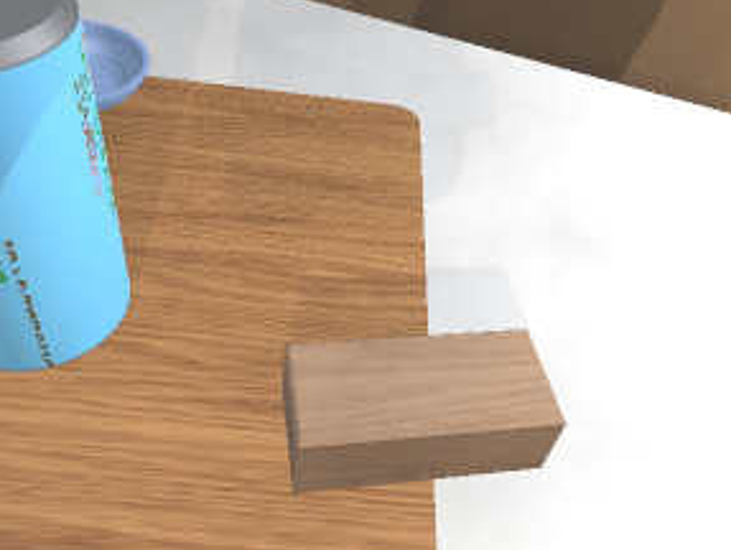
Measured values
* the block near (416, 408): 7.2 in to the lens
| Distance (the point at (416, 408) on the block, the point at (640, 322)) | 4.4 in |
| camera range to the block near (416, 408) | 7.2 in |
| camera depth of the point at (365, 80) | 13.6 in |
